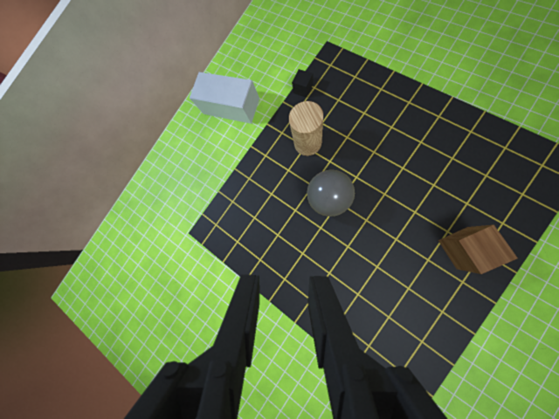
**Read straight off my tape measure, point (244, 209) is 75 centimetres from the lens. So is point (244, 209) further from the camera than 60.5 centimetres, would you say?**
Yes

